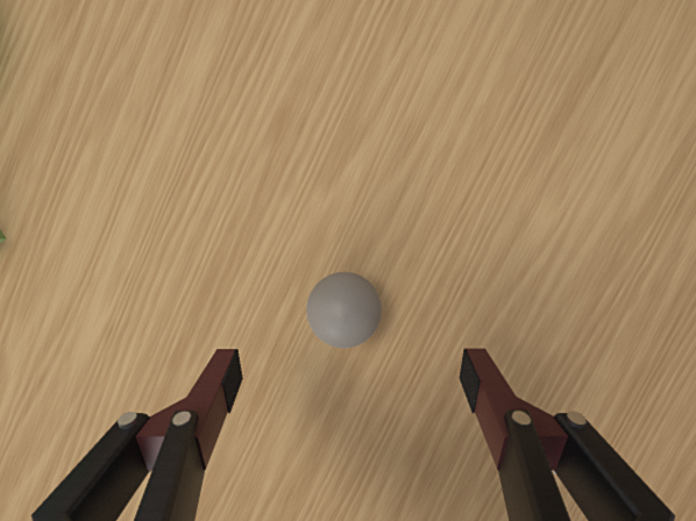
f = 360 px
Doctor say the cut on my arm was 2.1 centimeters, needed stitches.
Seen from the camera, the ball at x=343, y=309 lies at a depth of 17.3 centimeters.
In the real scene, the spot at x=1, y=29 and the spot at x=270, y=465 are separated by 30.2 centimeters, point to point.
